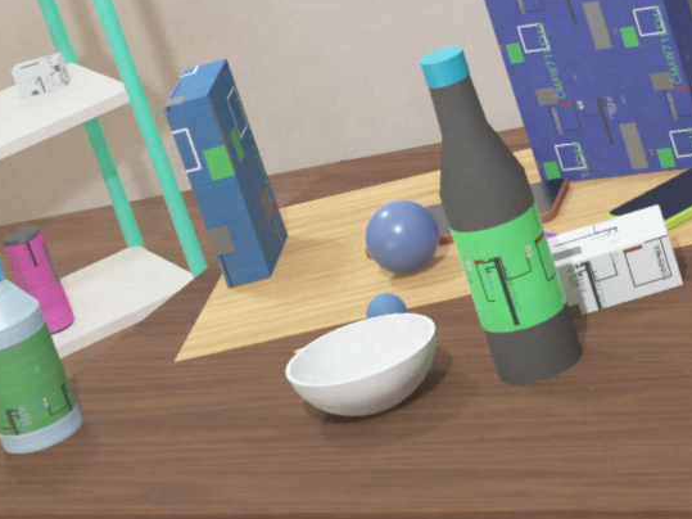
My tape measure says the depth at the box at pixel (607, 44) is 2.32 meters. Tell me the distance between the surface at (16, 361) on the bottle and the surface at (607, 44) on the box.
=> 0.49 meters.
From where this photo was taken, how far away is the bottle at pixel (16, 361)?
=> 2.2 meters.
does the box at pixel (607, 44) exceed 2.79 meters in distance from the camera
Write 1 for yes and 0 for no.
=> 0
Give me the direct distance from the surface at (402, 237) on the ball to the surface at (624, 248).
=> 0.22 meters.
